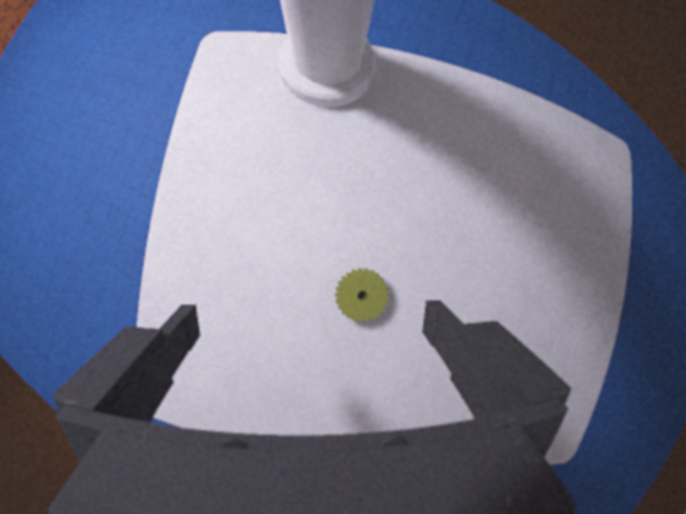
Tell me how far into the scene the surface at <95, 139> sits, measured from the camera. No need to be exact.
26 cm

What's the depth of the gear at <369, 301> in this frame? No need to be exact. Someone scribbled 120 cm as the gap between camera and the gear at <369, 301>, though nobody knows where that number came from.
27 cm

